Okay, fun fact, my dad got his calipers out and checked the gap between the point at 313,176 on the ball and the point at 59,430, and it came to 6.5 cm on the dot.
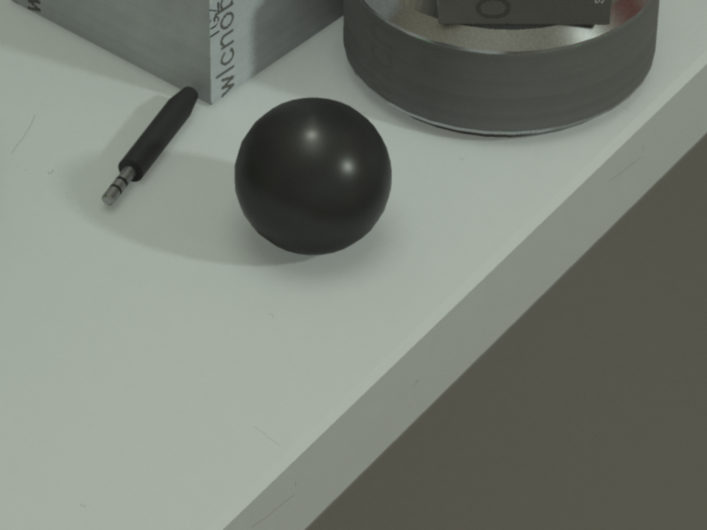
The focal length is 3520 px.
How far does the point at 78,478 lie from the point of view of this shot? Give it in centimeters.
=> About 59.8 cm
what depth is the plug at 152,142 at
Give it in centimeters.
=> About 66.4 cm
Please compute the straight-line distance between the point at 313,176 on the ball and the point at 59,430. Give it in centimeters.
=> 6.5 cm
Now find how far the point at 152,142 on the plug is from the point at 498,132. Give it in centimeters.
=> About 6.6 cm
